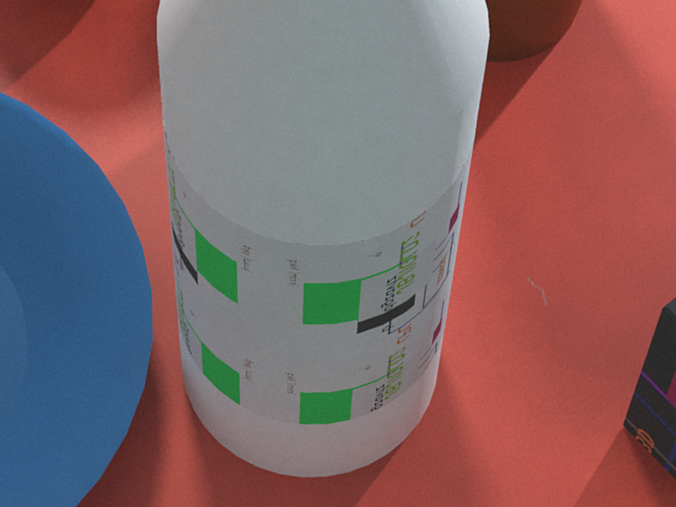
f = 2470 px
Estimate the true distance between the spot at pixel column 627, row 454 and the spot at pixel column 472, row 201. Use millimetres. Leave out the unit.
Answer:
93
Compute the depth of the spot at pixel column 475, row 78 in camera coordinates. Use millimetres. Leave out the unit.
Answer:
557
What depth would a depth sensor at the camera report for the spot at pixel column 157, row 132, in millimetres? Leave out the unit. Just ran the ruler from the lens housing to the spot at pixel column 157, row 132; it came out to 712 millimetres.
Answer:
712
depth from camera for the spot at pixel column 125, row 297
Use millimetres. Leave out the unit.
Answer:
667
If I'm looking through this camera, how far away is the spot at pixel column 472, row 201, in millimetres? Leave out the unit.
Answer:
705
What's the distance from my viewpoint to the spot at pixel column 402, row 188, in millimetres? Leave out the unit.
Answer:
527
